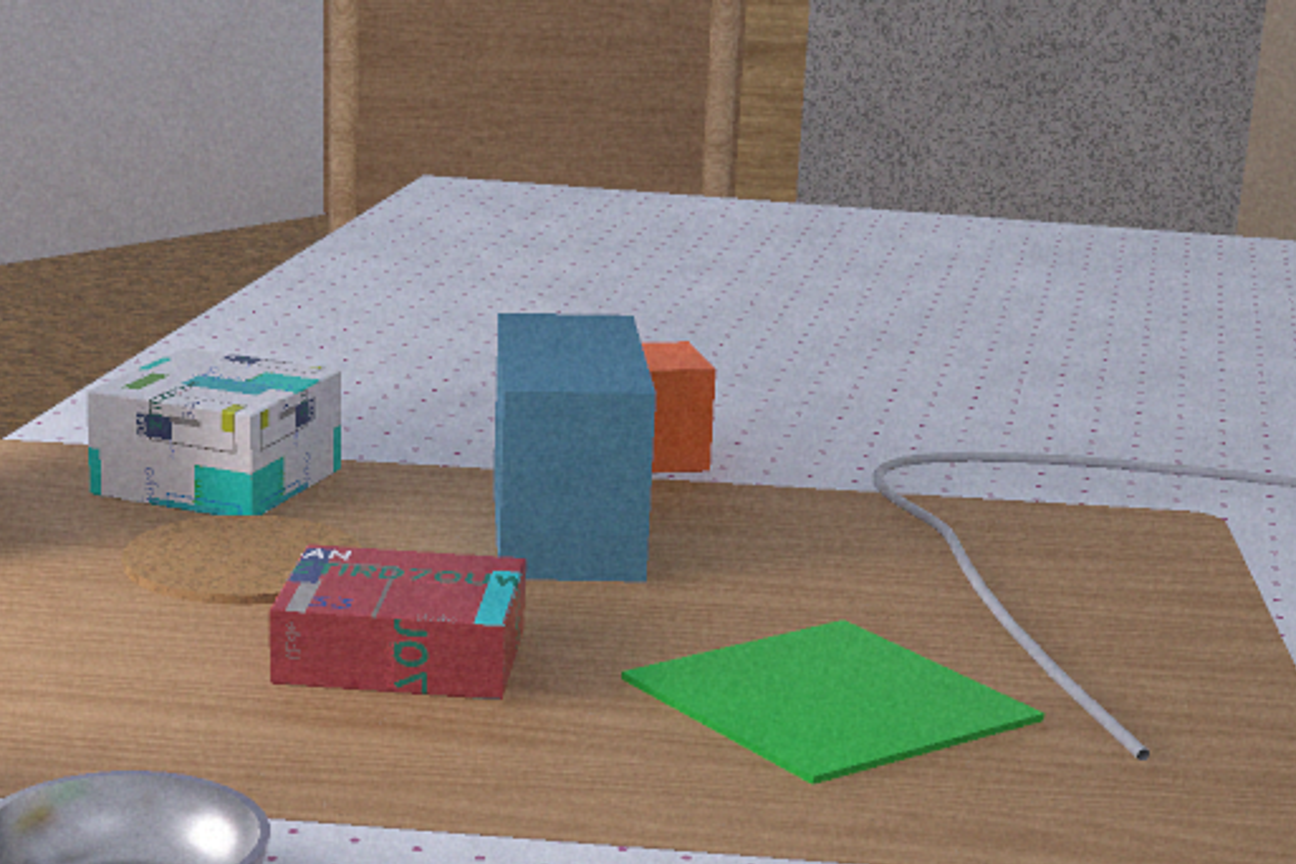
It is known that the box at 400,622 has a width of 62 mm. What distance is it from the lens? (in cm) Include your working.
Actual size ≈ 6.2 cm (given)
Opposite edges: (271, 613), (520, 629)
Size in the image = √((520 - 271)² + (629 - 613)²) = 250 px
Focal length ≈ 2510 px
Depth = focal length · actual size / size in the image = 2510 · 6.2 / 250 = 62.2 cm
